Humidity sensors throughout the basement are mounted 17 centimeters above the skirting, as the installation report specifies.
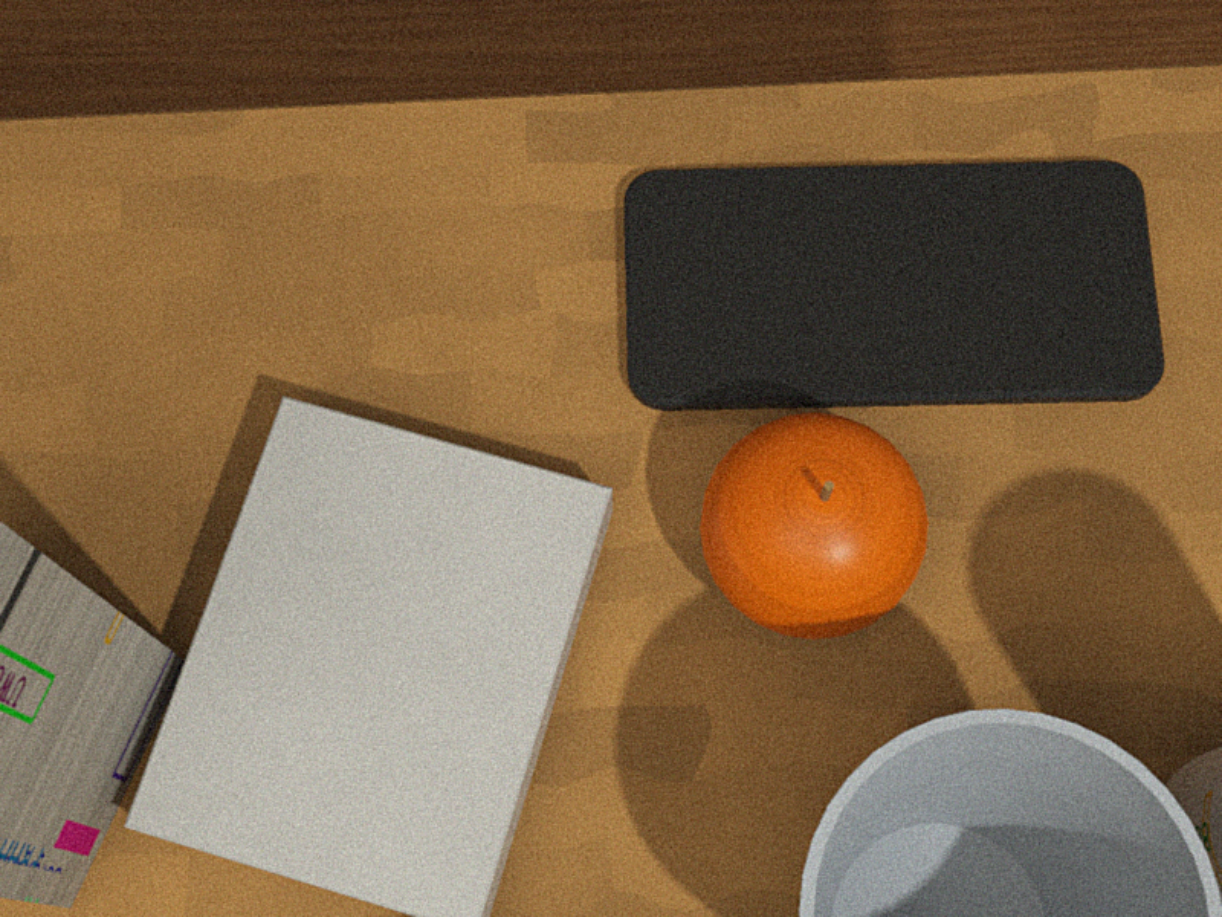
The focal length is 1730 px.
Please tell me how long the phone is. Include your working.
Distance ≈ 50.5 cm
Opposite edges: (626, 290), (1153, 280)
Apparent span = √((1153 − 626)² + (290 − 280)²) = 527 px
Actual span = distance × apparent span ÷ focal length = 50.5 × 527 ÷ 1730 = 15.4 cm
